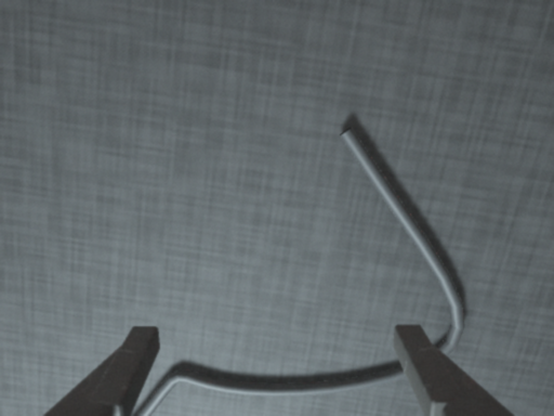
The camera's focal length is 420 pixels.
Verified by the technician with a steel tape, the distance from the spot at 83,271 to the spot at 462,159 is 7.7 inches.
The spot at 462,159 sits 7.7 inches from the camera.
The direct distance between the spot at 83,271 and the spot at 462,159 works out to 7.7 inches.
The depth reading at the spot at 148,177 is 7.9 inches.
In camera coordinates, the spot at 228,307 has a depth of 8.6 inches.
